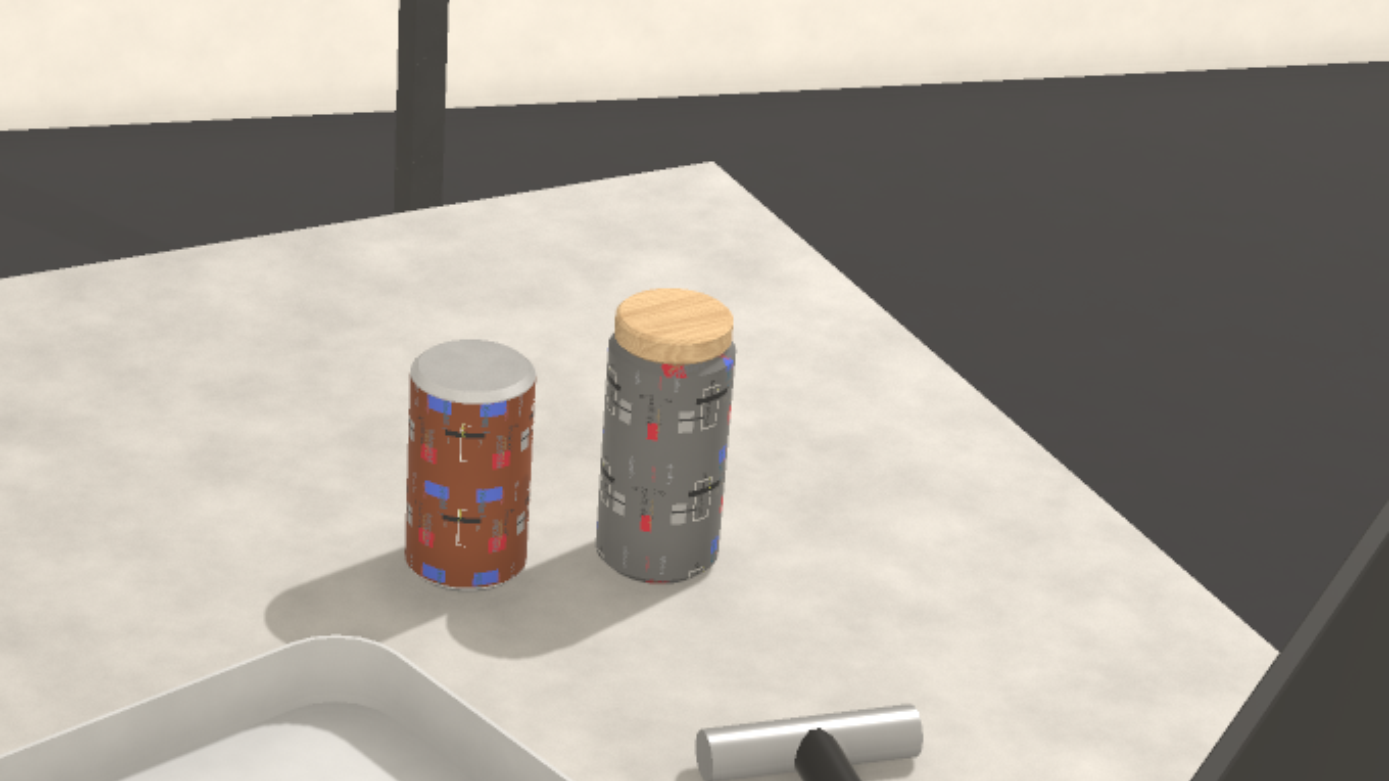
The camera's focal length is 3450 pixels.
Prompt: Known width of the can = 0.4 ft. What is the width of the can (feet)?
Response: 0.4 ft.

